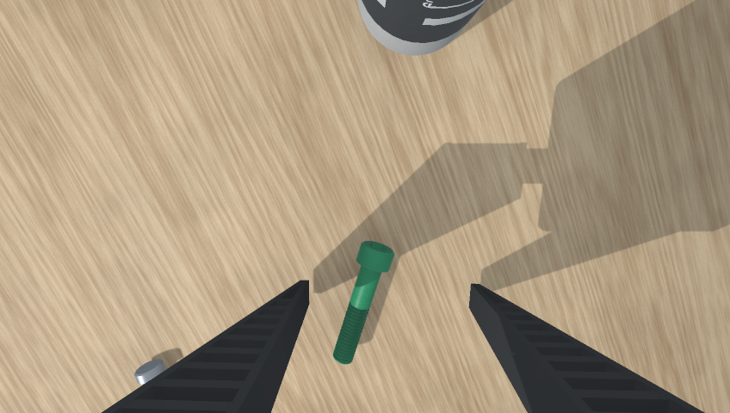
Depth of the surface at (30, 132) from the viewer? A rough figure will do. 13 cm
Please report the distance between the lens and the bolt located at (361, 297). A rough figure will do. 13 cm
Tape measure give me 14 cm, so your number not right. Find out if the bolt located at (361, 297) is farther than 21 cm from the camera no
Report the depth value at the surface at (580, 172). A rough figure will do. 14 cm
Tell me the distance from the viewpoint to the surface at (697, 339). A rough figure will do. 16 cm
